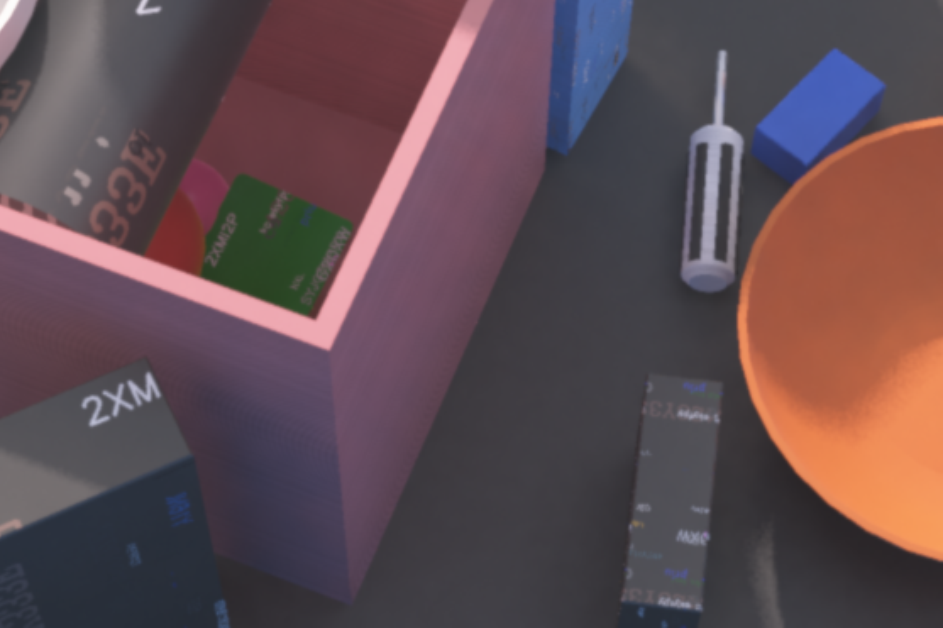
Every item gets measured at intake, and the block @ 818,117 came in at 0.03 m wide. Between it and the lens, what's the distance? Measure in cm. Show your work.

True size ≈ 3.0 cm (given)
Opposite edges: (791, 92), (843, 145)
Apparent size = √((843 − 791)² + (145 − 92)²) = 74 px
Focal length ≈ 2740 px
Depth = focal length × true size / apparent size = 2740 × 3.0 / 74 = 111.1 cm
